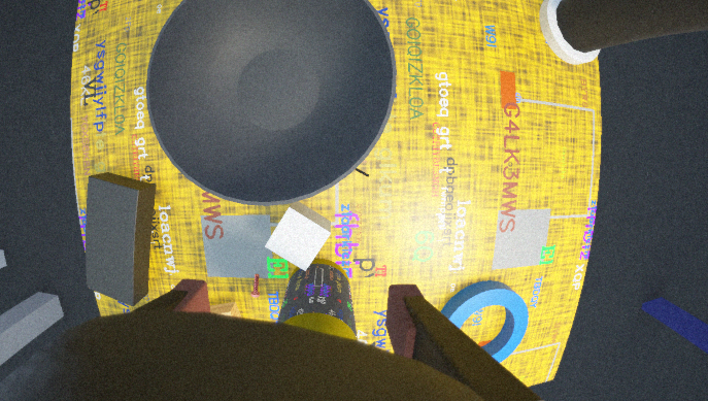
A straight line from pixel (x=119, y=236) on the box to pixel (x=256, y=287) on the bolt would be 15.7 cm long.
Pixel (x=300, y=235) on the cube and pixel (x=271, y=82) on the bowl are 14.8 cm apart.
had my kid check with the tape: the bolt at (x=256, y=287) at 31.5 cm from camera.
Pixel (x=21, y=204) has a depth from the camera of 83 cm.
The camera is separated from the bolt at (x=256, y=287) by 31.5 cm.
